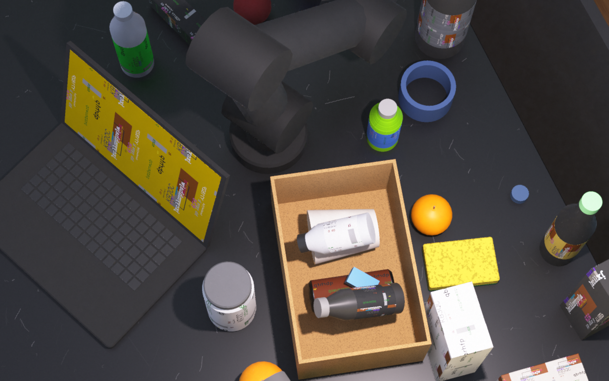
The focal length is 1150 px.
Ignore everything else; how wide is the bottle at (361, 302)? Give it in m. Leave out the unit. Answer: 0.05
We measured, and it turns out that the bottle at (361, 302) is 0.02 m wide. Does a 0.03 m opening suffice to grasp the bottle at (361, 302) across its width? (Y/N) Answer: Y
